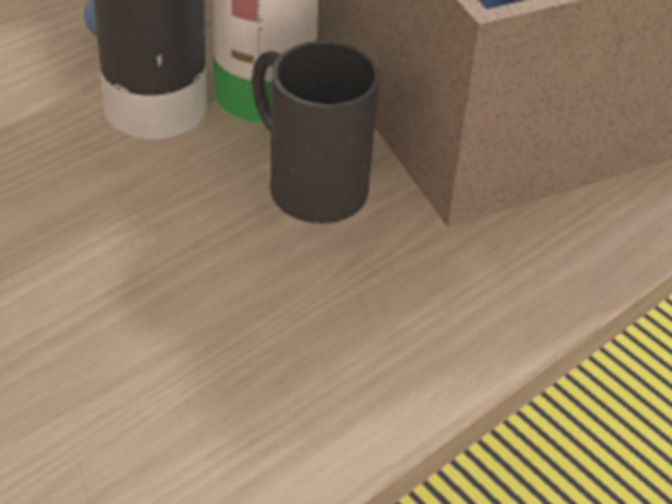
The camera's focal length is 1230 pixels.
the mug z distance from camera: 77.8 centimetres
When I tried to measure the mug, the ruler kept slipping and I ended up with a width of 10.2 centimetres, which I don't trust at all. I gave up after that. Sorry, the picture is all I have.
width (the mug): 6.7 centimetres
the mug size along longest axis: 12.1 centimetres
